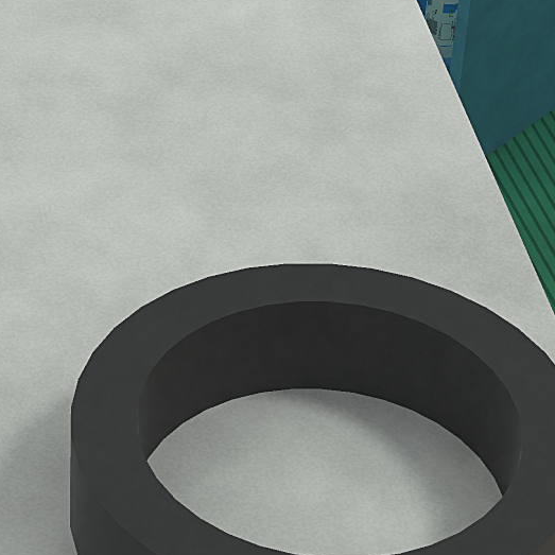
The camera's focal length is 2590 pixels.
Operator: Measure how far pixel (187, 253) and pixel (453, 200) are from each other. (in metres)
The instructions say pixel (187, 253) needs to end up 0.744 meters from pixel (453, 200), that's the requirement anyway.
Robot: About 0.067 meters, straight-line.
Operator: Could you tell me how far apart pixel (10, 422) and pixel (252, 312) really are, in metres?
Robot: It's about 0.056 meters.
